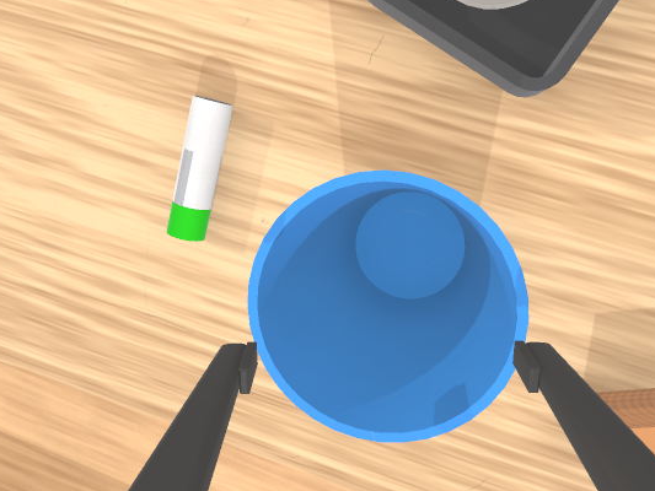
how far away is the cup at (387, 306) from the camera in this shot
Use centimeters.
~26.2cm.
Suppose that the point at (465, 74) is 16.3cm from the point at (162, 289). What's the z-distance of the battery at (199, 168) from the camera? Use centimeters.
~24.6cm.
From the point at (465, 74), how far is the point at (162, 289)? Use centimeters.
16.3cm.
